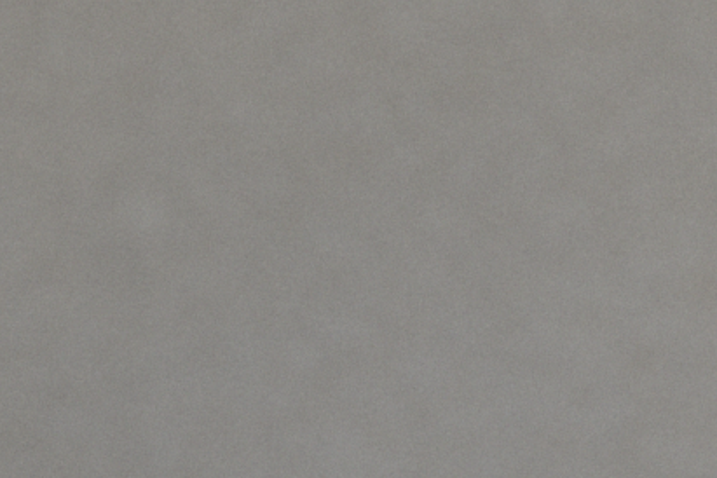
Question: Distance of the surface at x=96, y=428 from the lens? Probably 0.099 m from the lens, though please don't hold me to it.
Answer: About 0.456 m

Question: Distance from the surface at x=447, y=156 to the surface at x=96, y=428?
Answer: About 0.126 m

